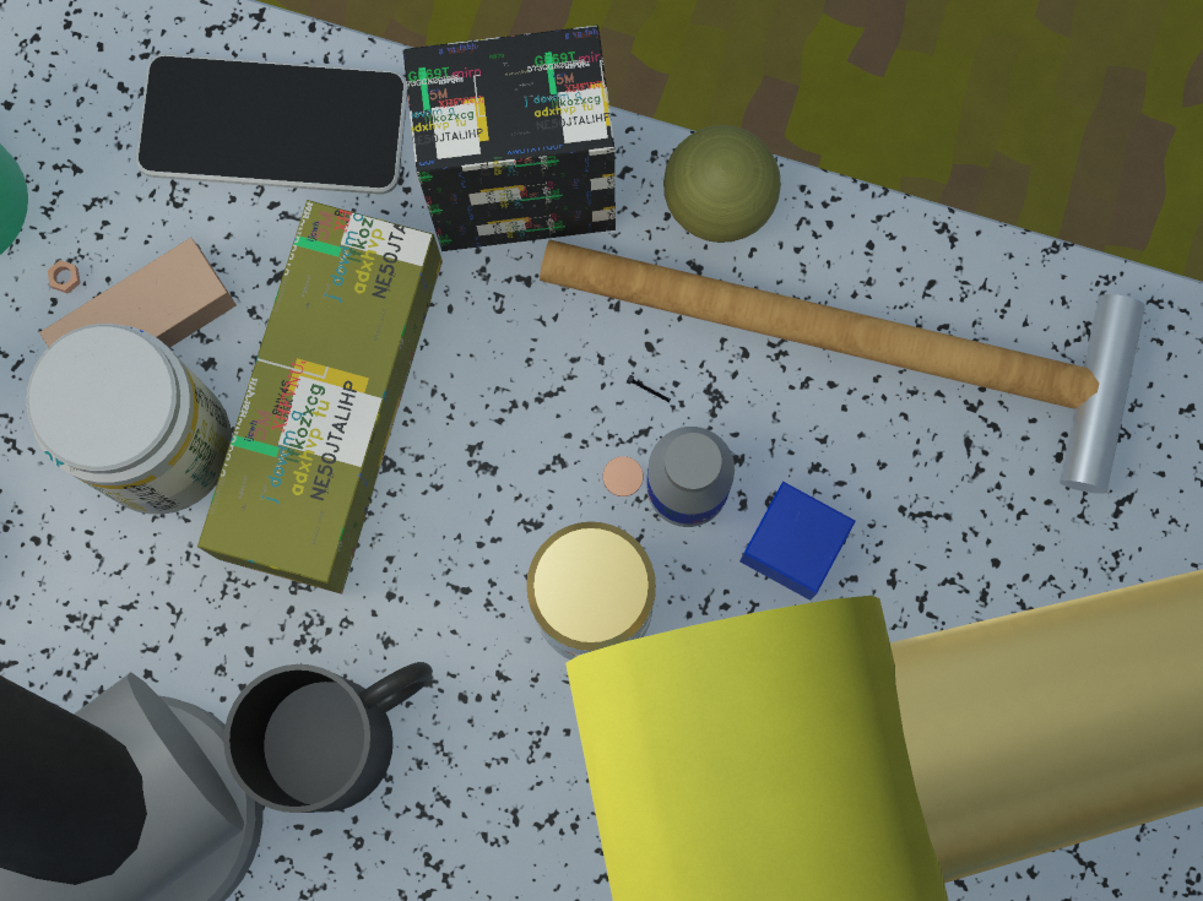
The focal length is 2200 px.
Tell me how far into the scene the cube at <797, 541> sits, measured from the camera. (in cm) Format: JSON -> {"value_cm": 120}
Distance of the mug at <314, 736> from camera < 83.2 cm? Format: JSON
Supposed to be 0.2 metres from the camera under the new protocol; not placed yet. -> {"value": false}
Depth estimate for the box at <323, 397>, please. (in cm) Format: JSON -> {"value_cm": 119.7}
